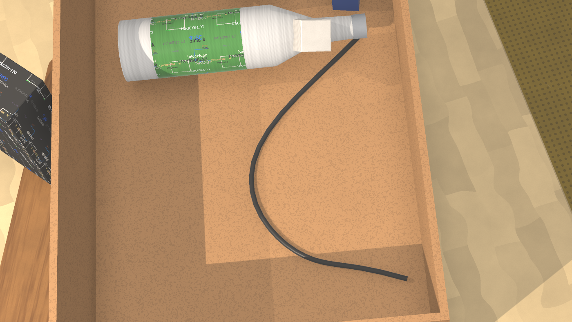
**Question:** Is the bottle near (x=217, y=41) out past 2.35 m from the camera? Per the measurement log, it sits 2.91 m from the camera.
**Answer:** Yes

